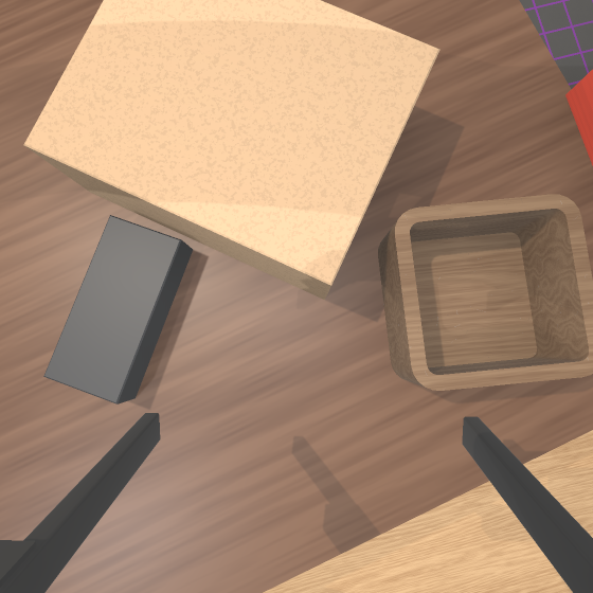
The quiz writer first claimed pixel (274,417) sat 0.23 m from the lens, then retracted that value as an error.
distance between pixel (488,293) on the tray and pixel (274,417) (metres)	0.149
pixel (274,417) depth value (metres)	0.254
